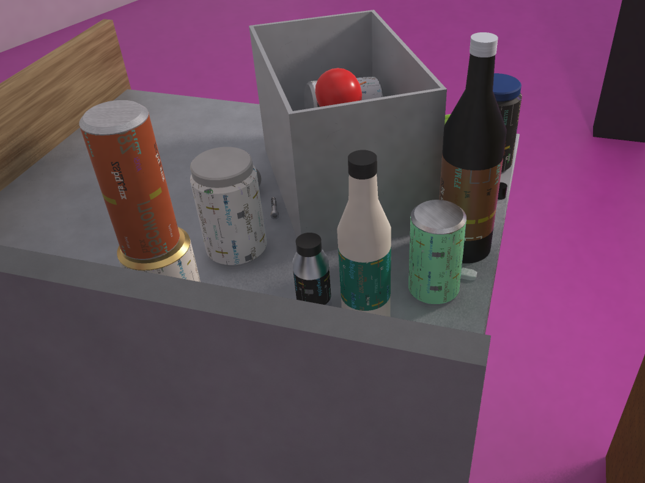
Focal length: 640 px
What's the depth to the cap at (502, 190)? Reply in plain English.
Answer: Maybe 97.9 centimetres.
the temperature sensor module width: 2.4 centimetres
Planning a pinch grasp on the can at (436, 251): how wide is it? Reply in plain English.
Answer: Just about 6.3 centimetres.
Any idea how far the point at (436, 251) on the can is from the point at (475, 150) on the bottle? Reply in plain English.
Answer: Somewhere around 12.9 centimetres.
